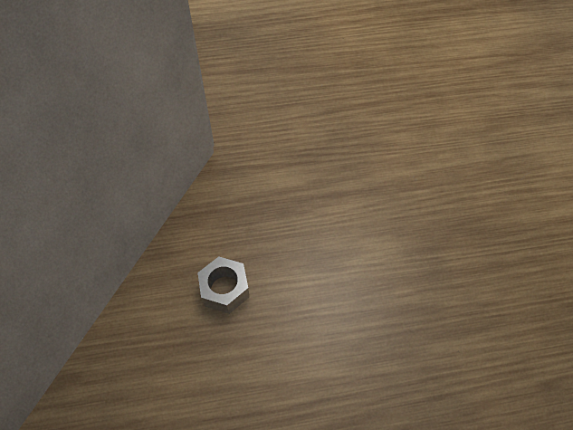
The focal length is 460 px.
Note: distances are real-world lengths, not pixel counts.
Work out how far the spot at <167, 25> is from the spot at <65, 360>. 0.22 m.
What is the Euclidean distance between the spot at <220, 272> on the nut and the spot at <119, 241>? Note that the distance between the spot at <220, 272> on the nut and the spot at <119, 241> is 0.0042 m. Roughly 0.071 m. The 0.0042 m figure must have the wrong number or unit.
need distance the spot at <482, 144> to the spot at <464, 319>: 0.166 m.
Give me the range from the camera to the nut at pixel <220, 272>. 0.326 m.
